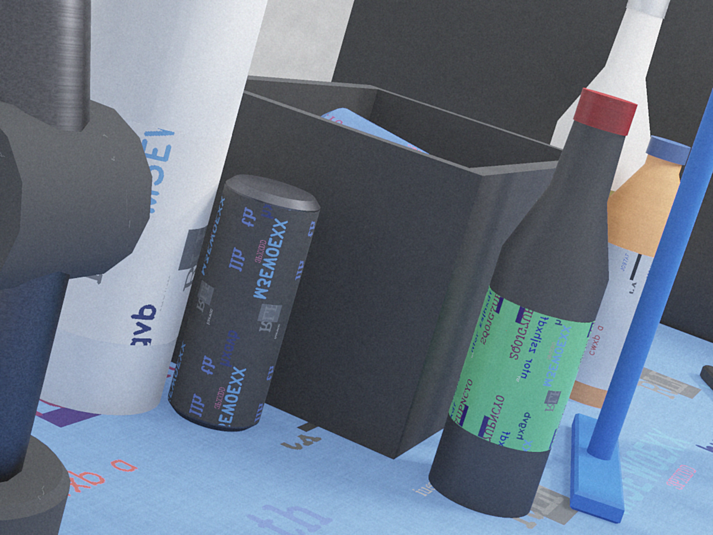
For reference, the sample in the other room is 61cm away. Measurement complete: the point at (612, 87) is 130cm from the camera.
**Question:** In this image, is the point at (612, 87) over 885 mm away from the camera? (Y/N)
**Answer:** Y

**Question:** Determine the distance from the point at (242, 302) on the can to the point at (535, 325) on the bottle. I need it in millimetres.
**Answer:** approximately 199 mm

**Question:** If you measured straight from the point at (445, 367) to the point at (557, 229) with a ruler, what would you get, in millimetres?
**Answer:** approximately 175 mm

